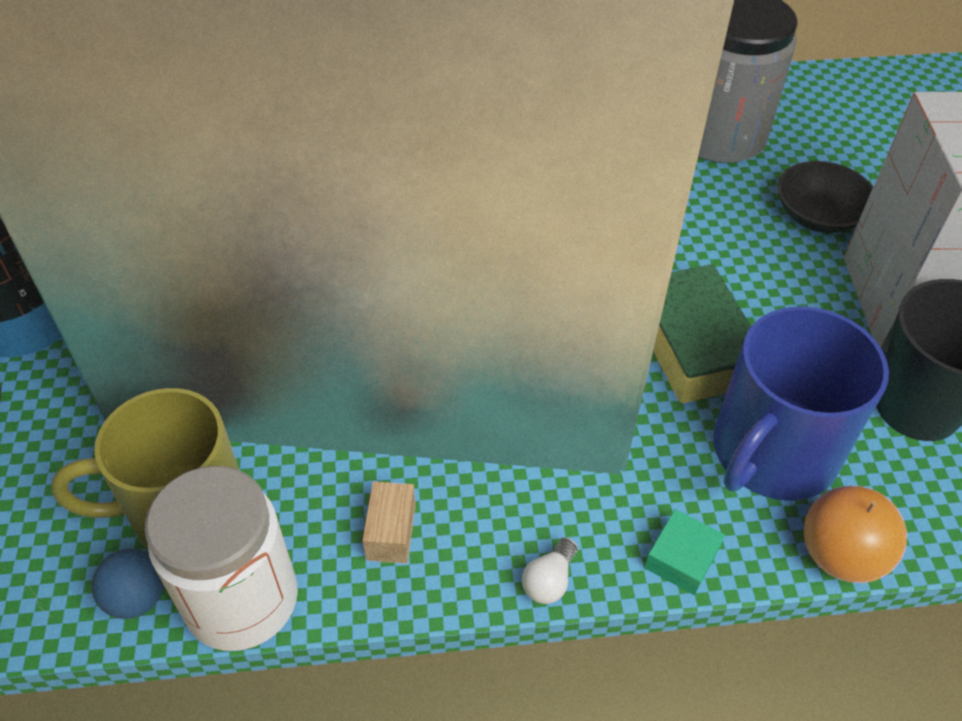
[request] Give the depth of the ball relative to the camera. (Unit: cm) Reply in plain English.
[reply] I'd say 58.2 centimeters.
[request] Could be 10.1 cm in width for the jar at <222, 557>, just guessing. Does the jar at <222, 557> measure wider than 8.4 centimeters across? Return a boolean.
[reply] False
